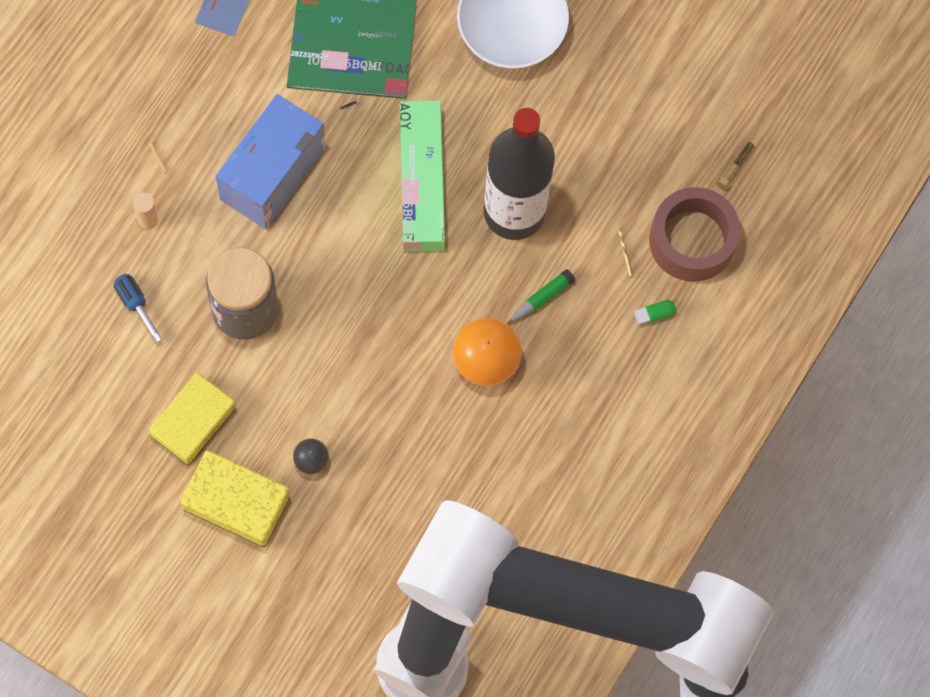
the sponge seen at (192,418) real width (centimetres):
6
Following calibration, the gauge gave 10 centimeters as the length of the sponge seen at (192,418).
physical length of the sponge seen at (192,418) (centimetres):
10
